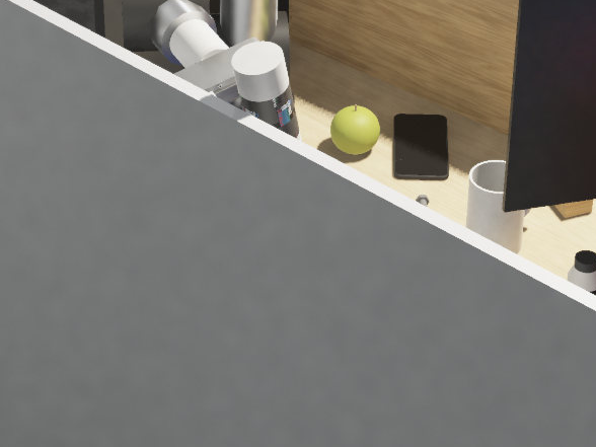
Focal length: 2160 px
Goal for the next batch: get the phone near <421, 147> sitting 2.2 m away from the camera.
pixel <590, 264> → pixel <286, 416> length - 0.42 m
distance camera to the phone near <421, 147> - 2.99 m
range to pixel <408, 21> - 3.06 m
